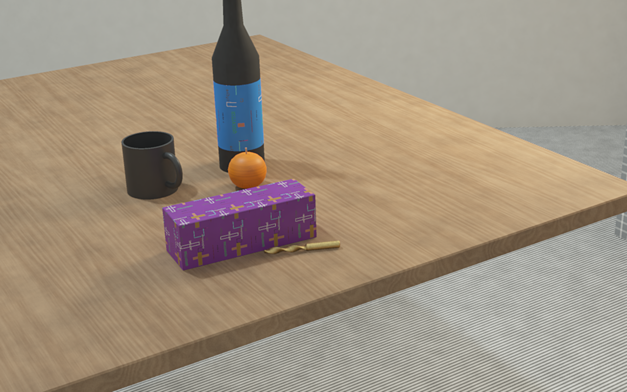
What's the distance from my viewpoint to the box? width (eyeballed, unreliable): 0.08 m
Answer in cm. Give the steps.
Physical span ≈ 8.9 cm
Edges: (234, 191), (247, 253)
Span in the image = √((247 - 234)² + (253 - 191)²) = 63 px
Focal length ≈ 950 px
Distance from the camera = focal length × physical span / span in the image = 950 × 8.9 / 63 = 134.2 cm
